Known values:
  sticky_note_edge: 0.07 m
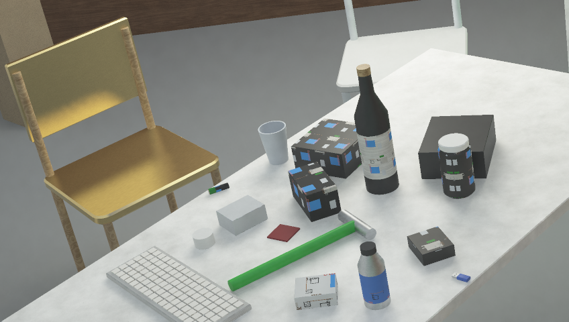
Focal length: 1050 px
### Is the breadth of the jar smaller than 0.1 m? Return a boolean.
true

